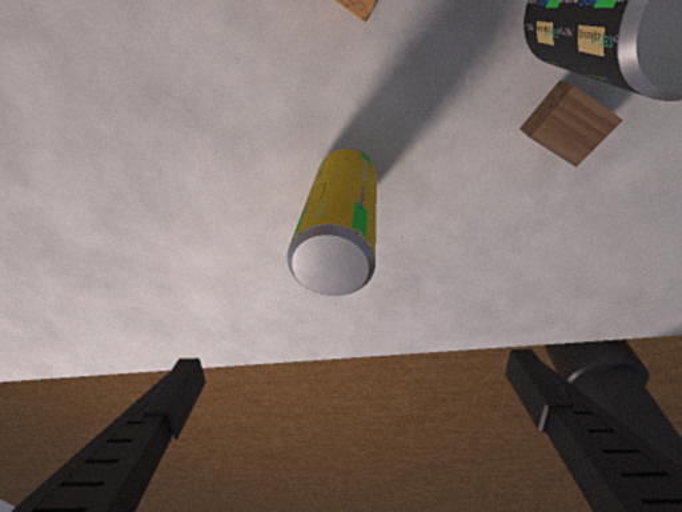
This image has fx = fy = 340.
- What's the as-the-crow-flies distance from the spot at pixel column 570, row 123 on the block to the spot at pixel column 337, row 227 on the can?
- 19.2 centimeters.
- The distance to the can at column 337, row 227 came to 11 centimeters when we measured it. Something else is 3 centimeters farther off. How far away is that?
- 14 centimeters.
